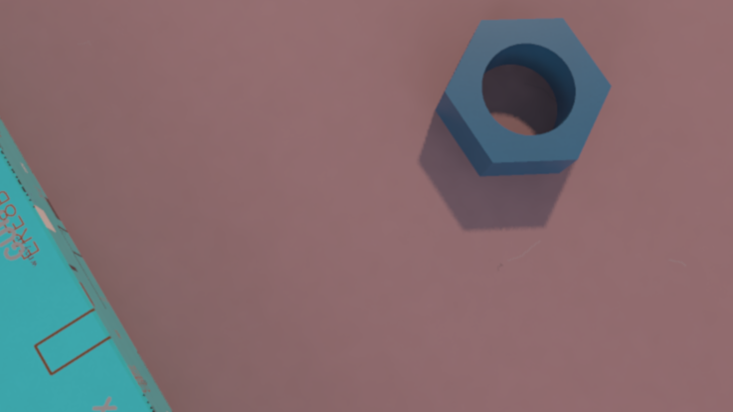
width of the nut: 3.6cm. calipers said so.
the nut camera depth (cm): 27.2
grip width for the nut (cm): 3.6
